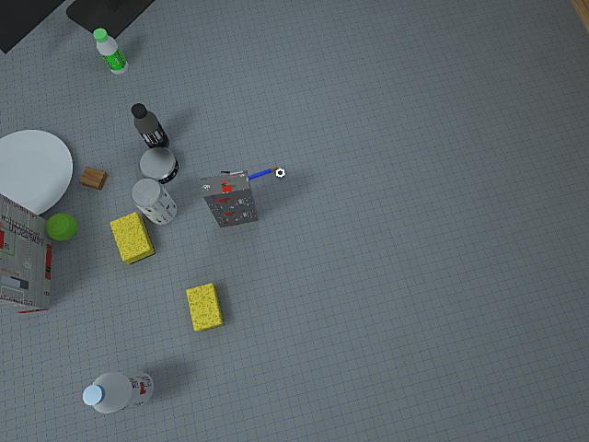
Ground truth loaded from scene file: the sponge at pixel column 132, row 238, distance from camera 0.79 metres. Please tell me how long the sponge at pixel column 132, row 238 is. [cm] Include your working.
Depth ≈ 79.0 cm (as stated)
Edge pixels: (124, 217), (140, 260)
Apparent size = √((140 − 124)² + (260 − 217)²) = 46 px
Focal length ≈ 440 px
Actual size = depth × apparent size ÷ focal length = 79.0 × 46 ÷ 440 = 8.3 cm
